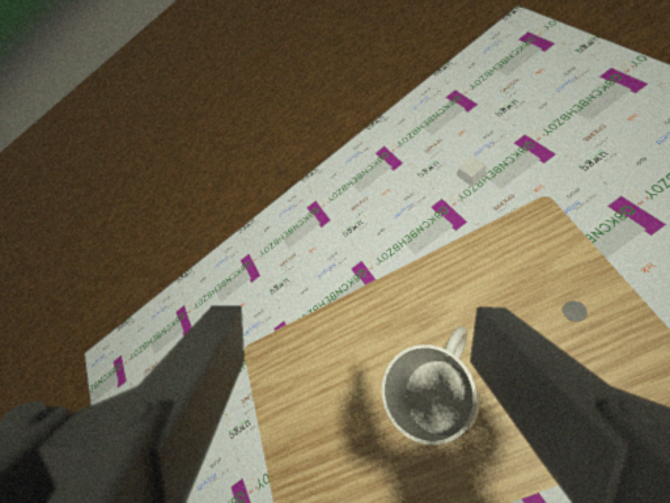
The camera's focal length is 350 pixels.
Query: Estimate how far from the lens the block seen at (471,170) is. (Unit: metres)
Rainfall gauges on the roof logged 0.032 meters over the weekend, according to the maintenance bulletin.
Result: Roughly 0.517 meters from the viewpoint.
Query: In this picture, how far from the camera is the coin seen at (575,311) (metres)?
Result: That's 0.418 meters.
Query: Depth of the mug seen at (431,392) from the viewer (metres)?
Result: About 0.44 meters.
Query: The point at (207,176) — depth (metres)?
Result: Approximately 2.254 meters.
